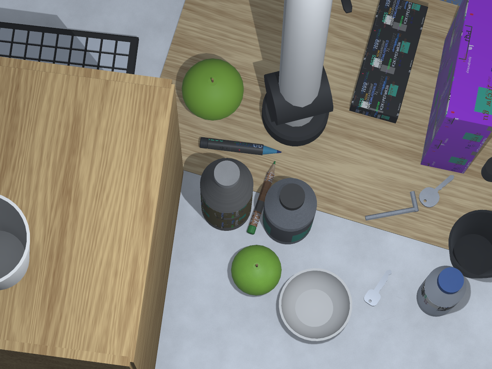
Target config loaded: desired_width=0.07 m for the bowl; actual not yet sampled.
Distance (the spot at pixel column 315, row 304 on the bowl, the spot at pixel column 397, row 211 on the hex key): 0.16 m
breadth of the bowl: 0.09 m
